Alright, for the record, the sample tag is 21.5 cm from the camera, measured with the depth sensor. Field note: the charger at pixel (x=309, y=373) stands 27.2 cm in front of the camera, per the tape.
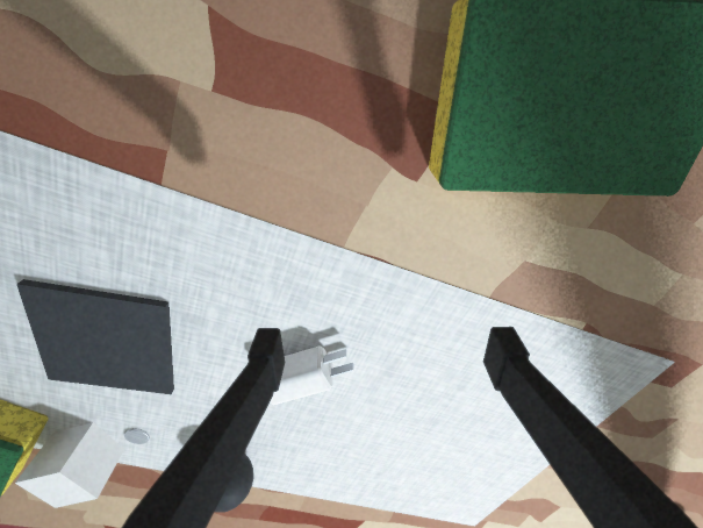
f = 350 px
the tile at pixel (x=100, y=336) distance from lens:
27.8 cm
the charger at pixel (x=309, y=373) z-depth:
27.2 cm
